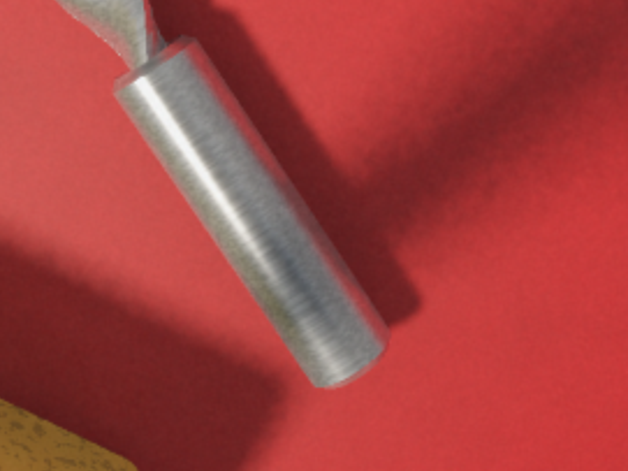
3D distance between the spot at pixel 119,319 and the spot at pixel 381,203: 32 mm
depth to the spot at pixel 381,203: 159 mm
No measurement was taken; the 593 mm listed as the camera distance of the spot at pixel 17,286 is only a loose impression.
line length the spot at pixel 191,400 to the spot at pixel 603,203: 52 mm
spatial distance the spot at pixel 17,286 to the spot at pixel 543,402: 61 mm
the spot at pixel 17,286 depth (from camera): 165 mm
